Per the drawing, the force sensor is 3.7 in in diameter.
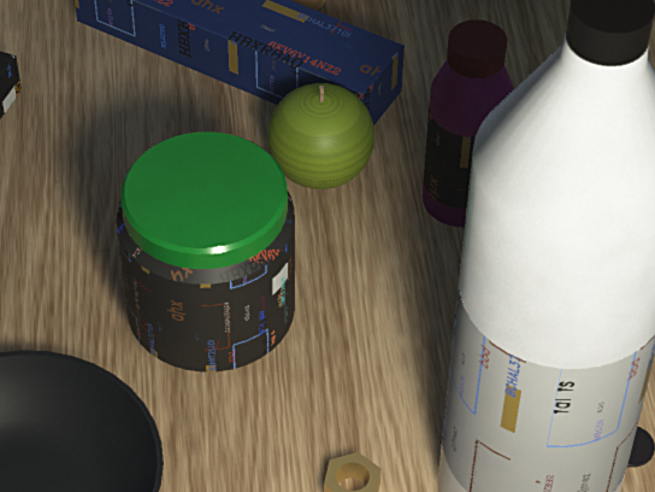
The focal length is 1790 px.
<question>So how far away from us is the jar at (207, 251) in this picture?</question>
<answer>33.5 in</answer>
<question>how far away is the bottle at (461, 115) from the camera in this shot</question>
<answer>36.6 in</answer>
